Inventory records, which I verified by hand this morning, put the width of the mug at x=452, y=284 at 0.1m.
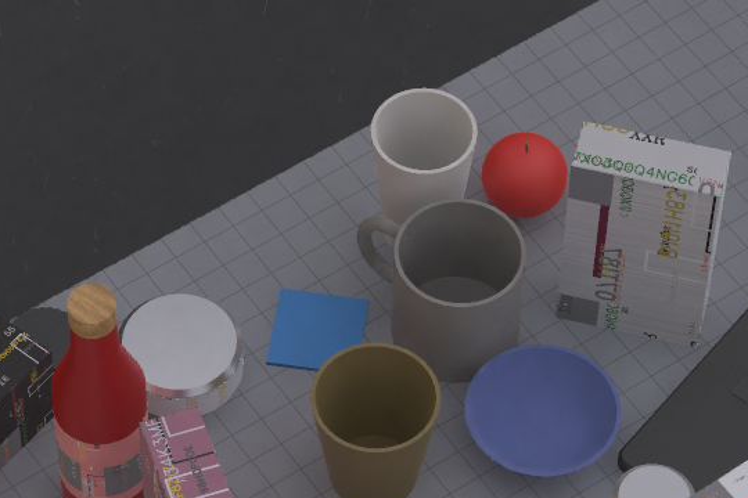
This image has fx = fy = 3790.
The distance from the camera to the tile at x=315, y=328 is 2.7m.
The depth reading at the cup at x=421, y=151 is 2.8m.
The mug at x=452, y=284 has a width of 0.1m.
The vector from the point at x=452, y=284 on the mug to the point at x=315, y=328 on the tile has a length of 0.1m.
